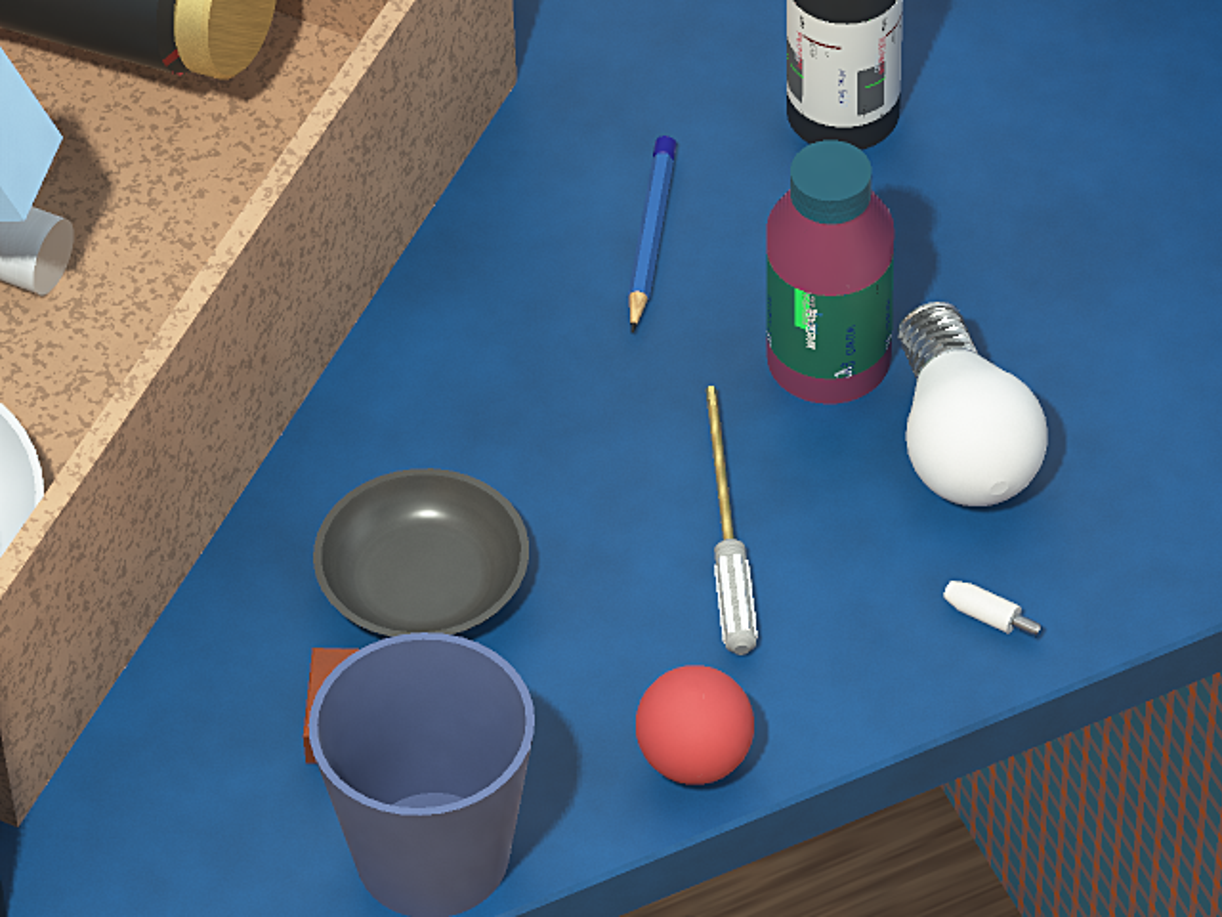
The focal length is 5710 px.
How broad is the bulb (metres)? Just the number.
0.05
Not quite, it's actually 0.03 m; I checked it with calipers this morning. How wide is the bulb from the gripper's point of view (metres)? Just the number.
0.03
